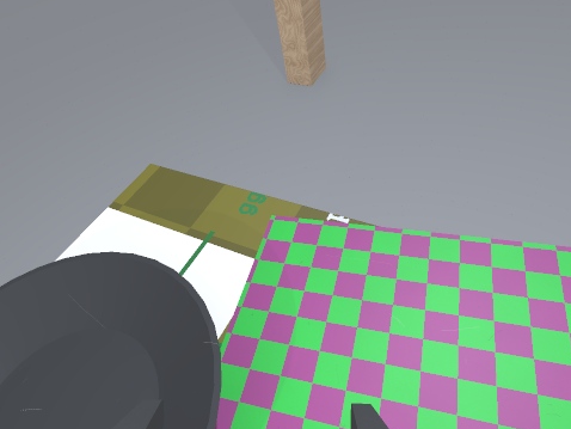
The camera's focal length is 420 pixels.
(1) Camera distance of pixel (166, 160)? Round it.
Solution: 72 inches
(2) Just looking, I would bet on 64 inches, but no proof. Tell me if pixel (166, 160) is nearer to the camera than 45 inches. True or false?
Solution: false
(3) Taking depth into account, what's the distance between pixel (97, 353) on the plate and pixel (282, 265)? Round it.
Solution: 4 inches
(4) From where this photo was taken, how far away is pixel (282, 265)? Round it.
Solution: 9 inches
